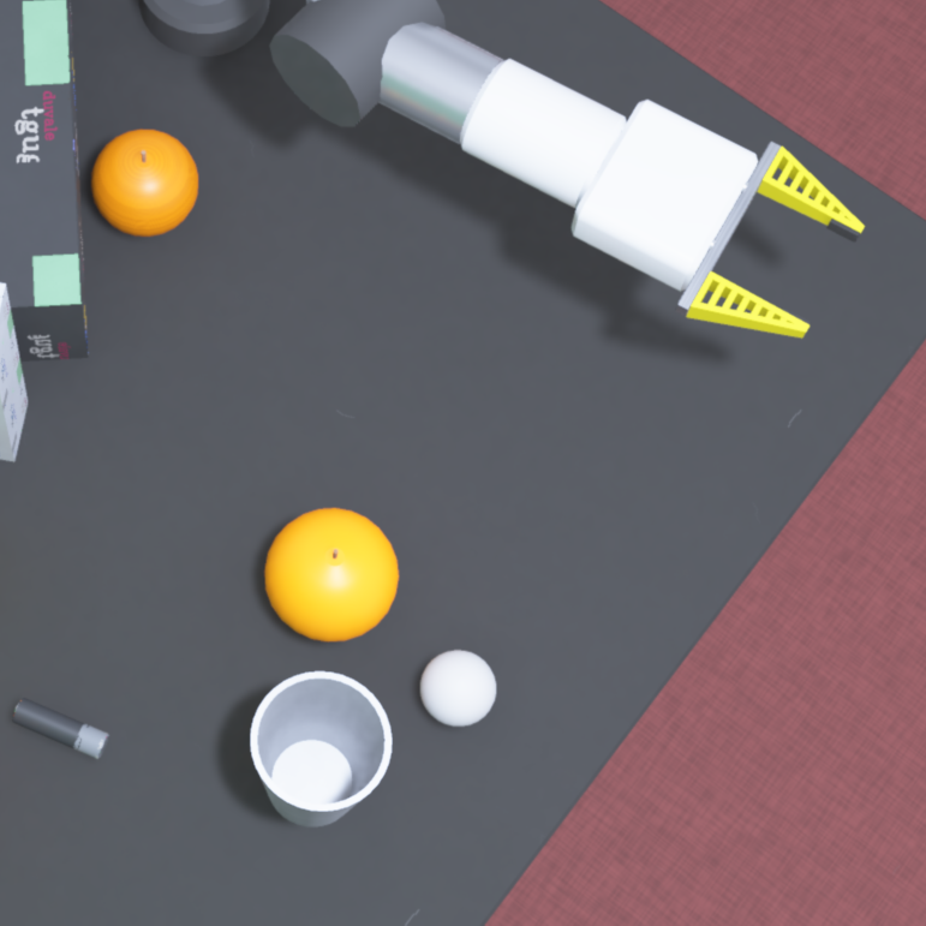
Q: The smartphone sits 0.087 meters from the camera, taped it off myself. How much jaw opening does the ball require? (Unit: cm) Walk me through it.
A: Distance ≈ 122.4 cm
Opposite edges: (420, 688), (495, 688)
Apparent span = 495 - 420 = 75 px
Focal length ≈ 2350 px
Real span = distance × apparent span / focal length = 122.4 × 75 / 2350 = 3.9 cm
